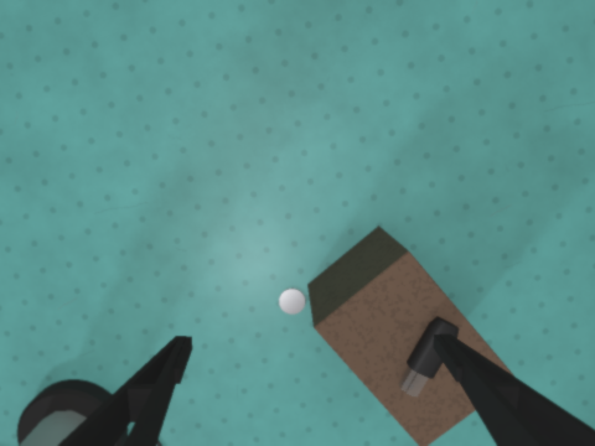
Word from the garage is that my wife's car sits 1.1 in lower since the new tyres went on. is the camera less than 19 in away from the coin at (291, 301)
yes
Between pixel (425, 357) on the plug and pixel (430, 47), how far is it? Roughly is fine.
9 in
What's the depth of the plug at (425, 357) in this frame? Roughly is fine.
11 in
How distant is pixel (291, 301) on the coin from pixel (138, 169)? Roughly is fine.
7 in
